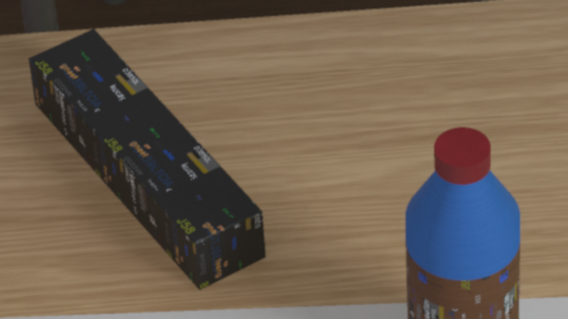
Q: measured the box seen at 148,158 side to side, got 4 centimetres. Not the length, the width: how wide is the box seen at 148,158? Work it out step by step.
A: Physical span ≈ 4.0 cm (given)
No estimate is needed, so the answer is 4.0 cm.
